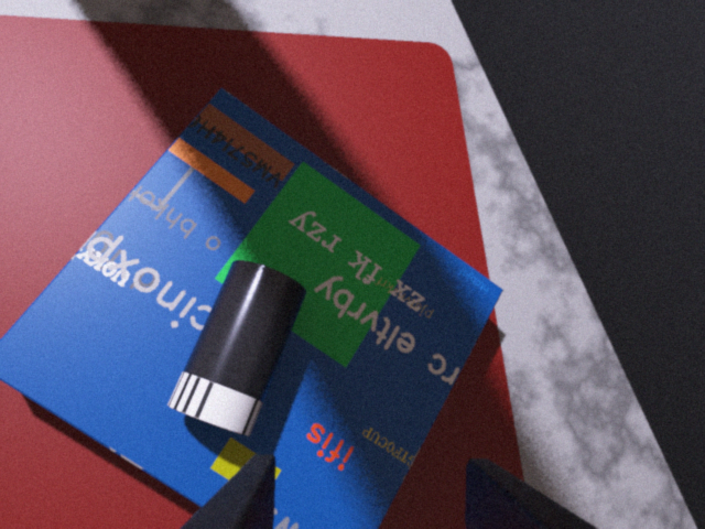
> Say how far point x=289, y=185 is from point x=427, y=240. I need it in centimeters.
7.3cm
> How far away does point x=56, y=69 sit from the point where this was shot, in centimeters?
27.3cm
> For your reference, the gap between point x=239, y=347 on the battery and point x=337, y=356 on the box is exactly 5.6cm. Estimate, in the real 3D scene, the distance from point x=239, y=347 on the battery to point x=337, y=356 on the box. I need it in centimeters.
5.6cm
